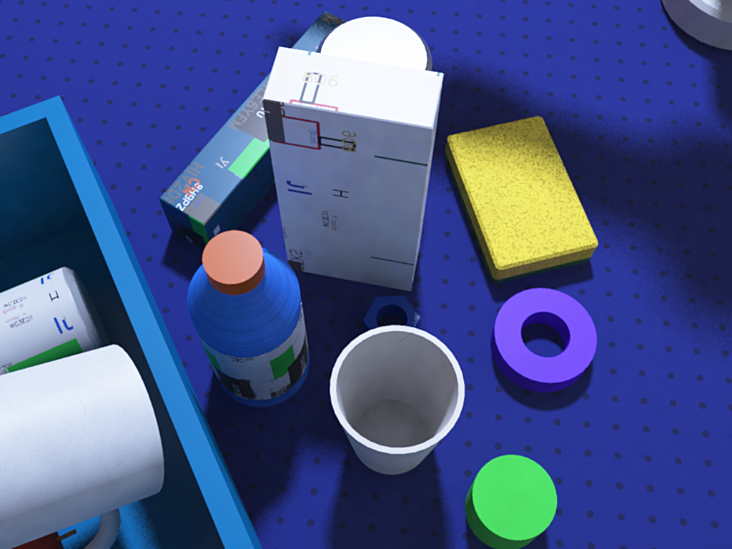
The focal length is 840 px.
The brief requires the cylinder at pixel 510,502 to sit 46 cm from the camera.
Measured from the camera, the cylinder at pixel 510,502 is 47.7 cm away.
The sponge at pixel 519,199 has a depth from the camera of 58.1 cm.
